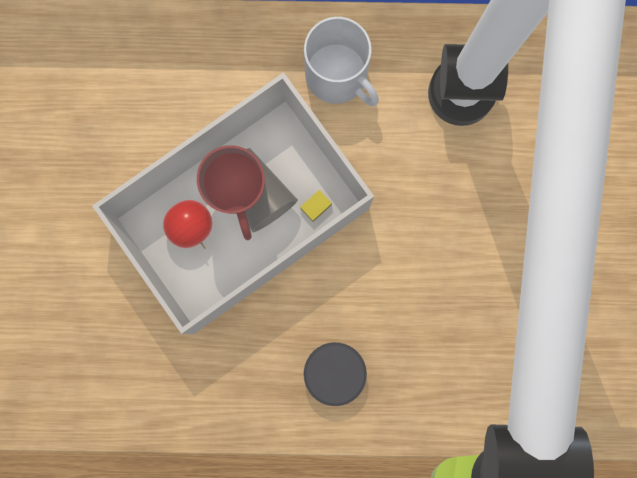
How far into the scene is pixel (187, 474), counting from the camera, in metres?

About 2.207m.

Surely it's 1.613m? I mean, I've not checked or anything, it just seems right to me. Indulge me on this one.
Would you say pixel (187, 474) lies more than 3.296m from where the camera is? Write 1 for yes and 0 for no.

0

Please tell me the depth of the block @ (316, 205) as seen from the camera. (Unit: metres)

Looks like 1.3m.

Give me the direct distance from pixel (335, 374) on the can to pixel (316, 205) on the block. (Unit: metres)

0.232m or so.

